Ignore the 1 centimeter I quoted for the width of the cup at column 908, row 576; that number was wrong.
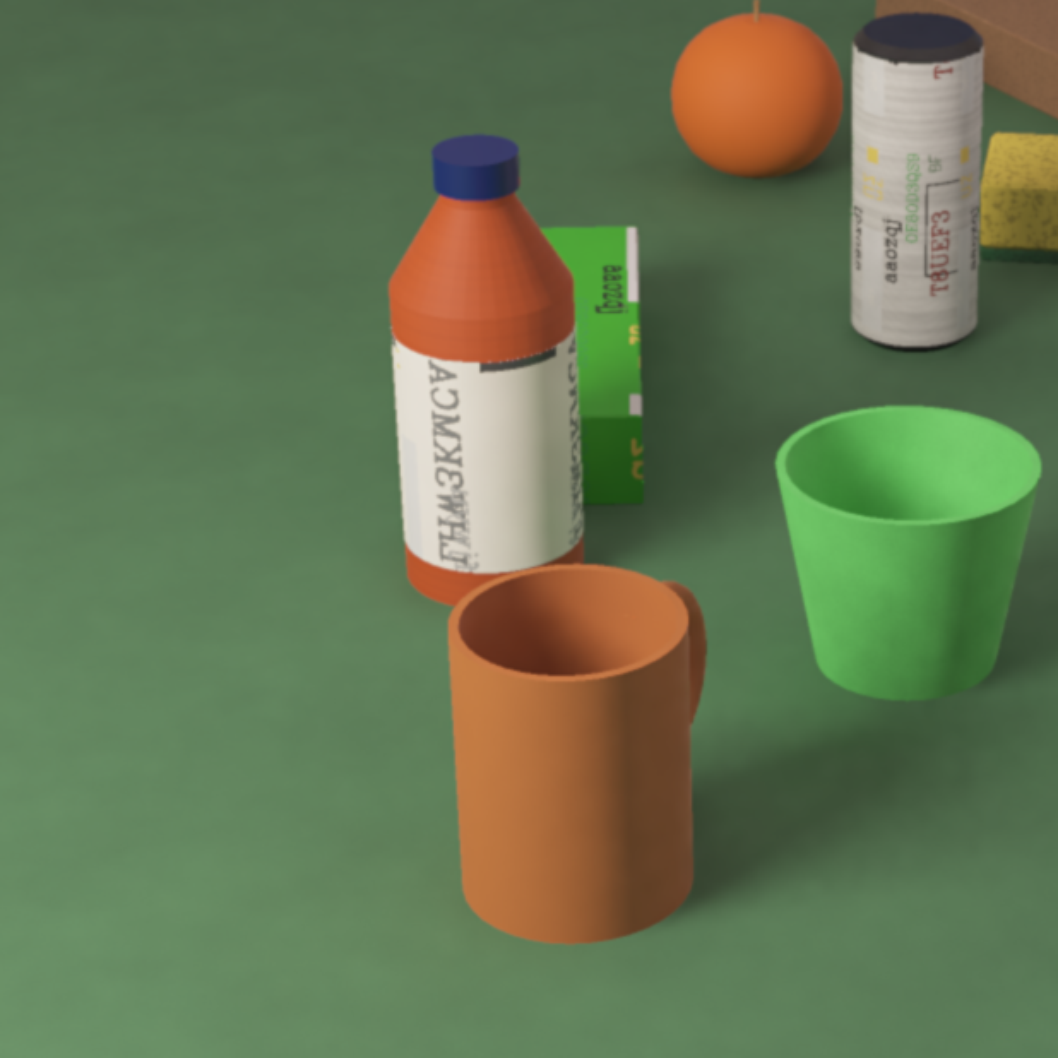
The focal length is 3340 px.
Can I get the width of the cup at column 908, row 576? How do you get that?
Depth ≈ 113.2 cm
Opposite edges: (795, 552), (1021, 552)
Apparent size = 1021 − 795 = 226 px
Physical size = depth × apparent size / focal length = 113.2 × 226 / 3340 = 7.7 cm
